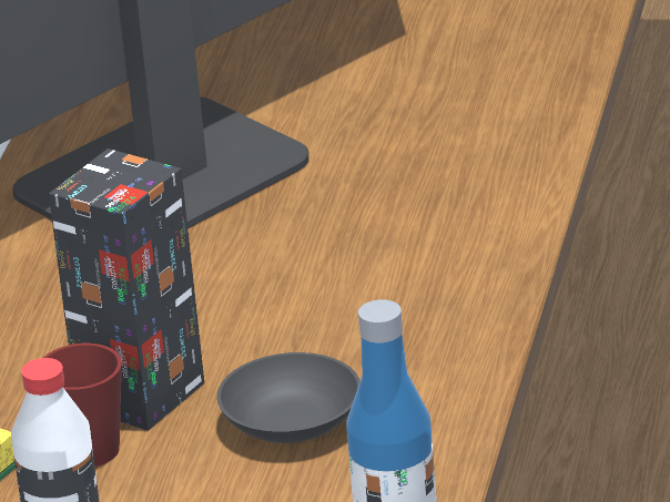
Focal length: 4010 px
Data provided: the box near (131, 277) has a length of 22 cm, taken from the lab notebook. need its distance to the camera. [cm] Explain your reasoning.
Real span = 22.0 cm (given)
Edges: (111, 149), (141, 428)
Span in the image = √((141 − 111)² + (428 − 149)²) = 281 px
Depth = focal length × real span ÷ span in the image = 4010 × 22.0 ÷ 281 = 314.0 cm
